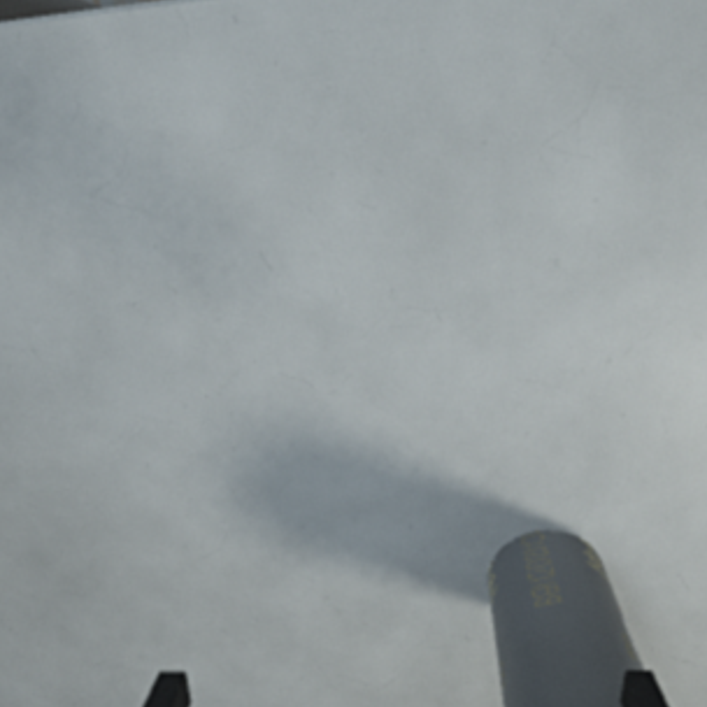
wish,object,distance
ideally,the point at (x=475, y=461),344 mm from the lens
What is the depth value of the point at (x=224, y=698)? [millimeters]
334 mm
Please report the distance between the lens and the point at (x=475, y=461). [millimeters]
274 mm
